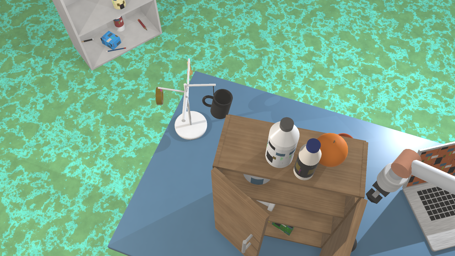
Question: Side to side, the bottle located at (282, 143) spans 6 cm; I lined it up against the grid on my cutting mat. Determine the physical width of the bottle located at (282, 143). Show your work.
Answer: True size: about 6.0 cm, as given
No estimate is needed, so the answer is 6.0 cm.
